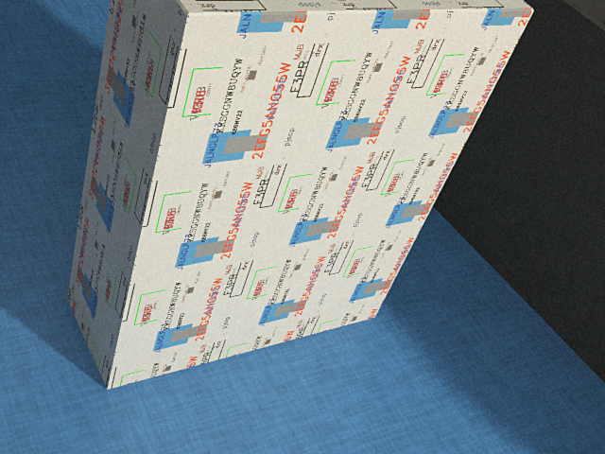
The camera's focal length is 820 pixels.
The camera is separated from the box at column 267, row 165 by 0.333 m.
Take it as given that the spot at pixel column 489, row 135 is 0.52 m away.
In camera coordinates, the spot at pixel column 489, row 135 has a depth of 0.52 m.
